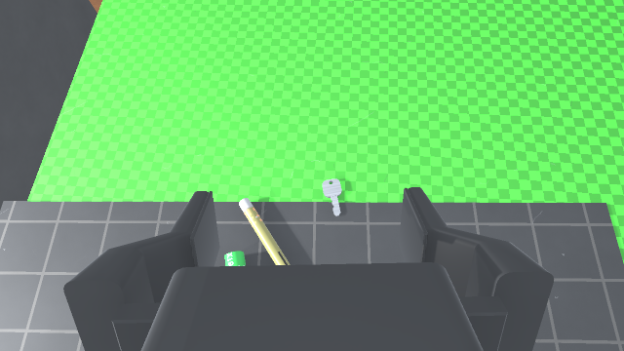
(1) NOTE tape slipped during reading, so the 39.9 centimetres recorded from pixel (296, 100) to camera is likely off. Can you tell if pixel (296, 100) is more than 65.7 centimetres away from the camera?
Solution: No
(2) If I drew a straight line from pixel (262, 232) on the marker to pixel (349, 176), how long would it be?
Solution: 10.8 centimetres
